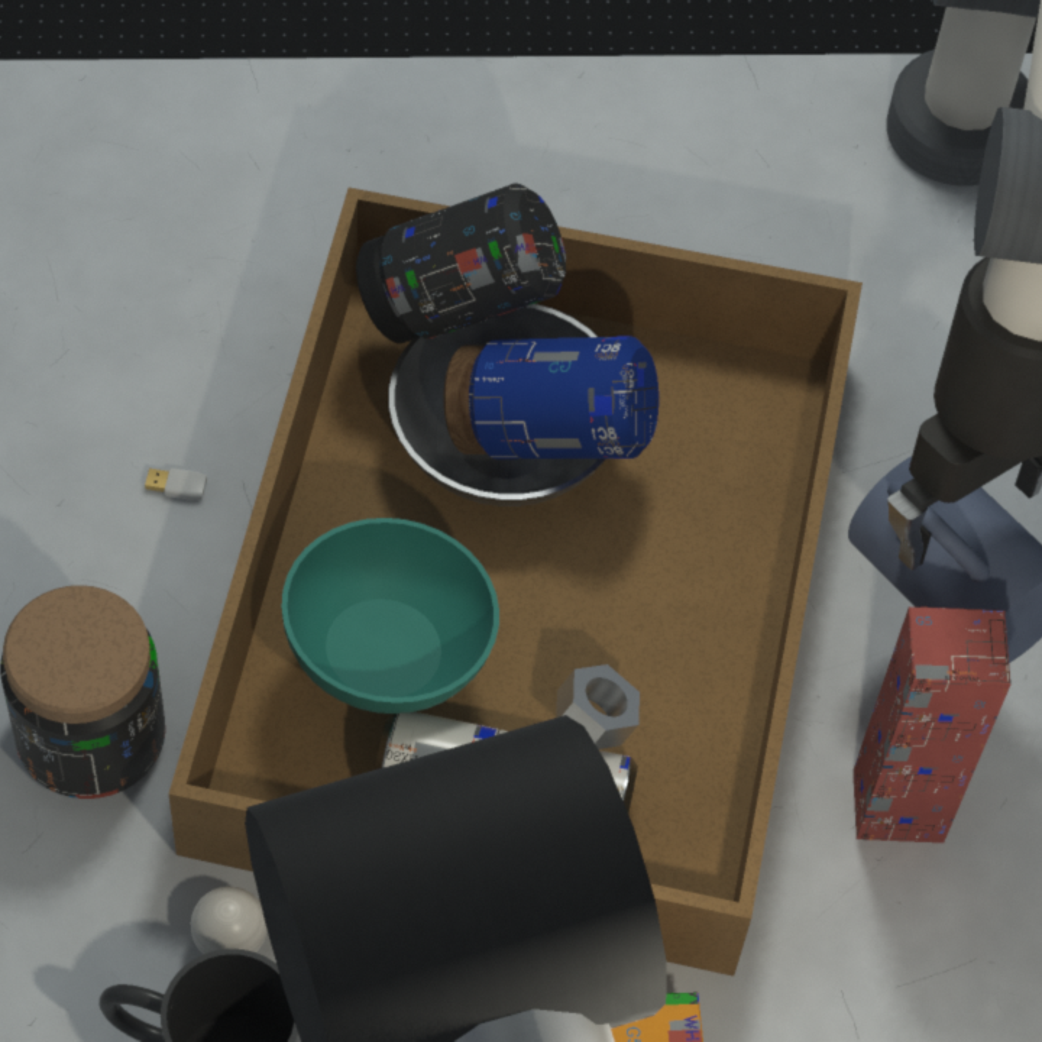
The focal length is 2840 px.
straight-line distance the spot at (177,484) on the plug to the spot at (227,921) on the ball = 0.29 meters.
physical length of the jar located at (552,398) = 0.12 meters.
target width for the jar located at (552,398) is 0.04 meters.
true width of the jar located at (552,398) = 0.06 meters.
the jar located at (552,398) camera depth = 1.54 meters.
